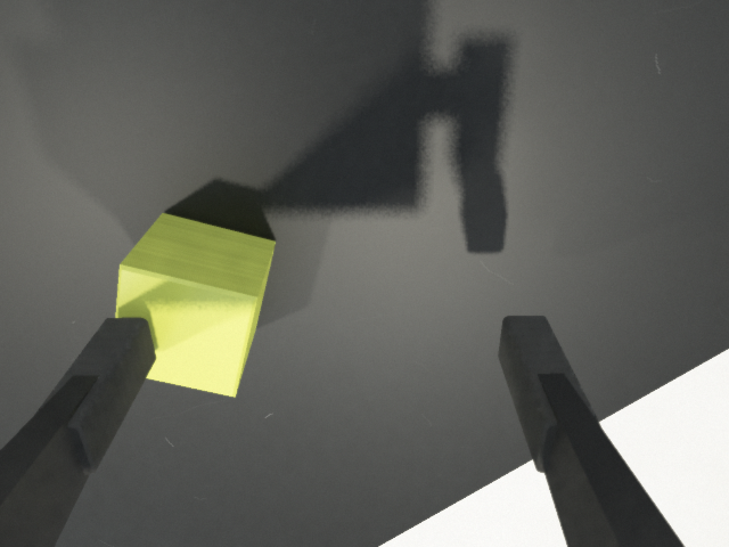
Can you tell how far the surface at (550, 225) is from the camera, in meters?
approximately 0.15m
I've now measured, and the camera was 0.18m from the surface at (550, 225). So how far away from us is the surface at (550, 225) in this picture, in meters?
0.18m
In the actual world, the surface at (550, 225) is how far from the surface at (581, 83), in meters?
approximately 0.04m
